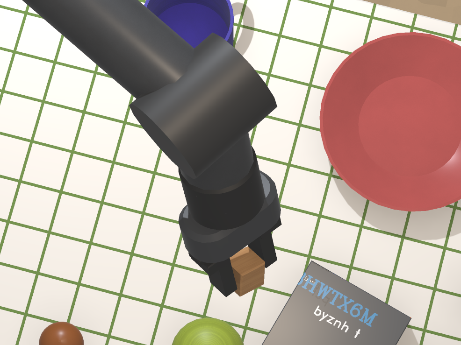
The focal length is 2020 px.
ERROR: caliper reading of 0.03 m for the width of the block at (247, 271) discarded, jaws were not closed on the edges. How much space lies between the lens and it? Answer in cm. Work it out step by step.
Real size ≈ 2.9 cm
Endpoints: (233, 272), (264, 268)
Size in pixels = sqrt((264 - 233)^2 + (272 - 268)^2) = 31 px
Distance = focal length * real size / size in pixels = 2020 * 2.9 / 31 = 189.0 cm
